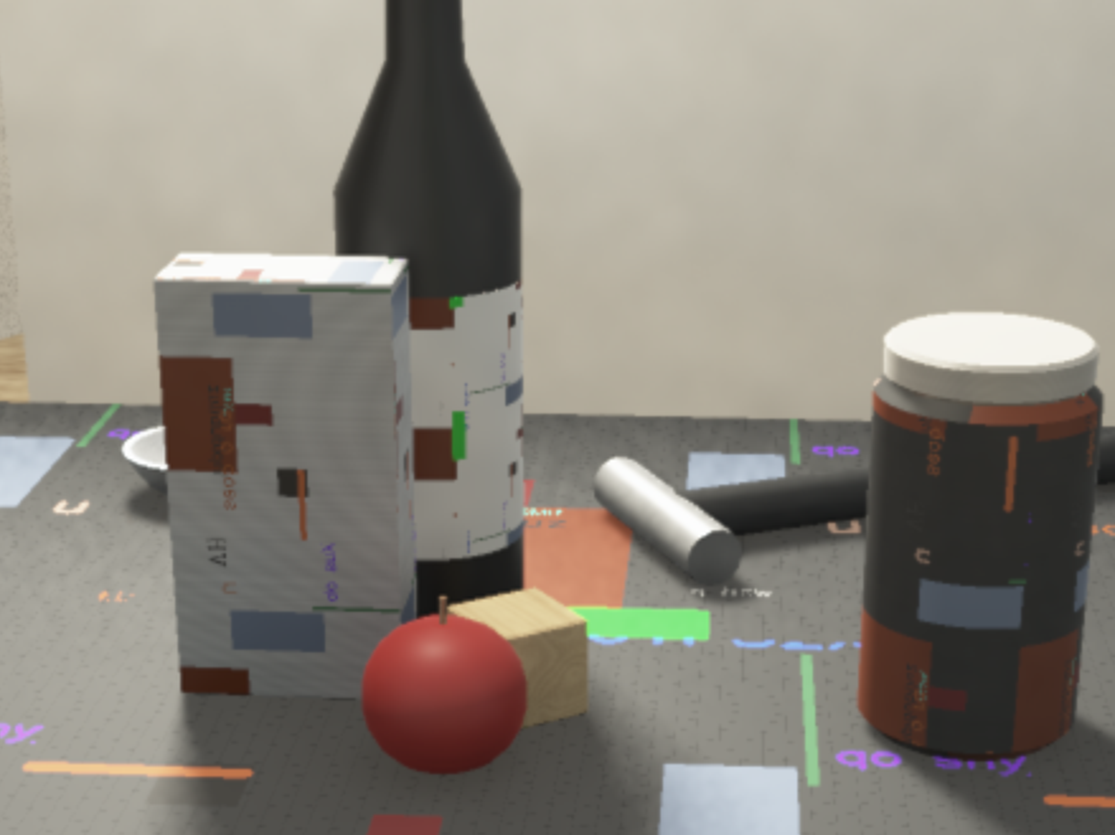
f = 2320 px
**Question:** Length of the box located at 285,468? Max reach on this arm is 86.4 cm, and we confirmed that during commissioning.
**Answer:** About 17.3 cm.

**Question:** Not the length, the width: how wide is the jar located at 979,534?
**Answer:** About 8.2 cm.

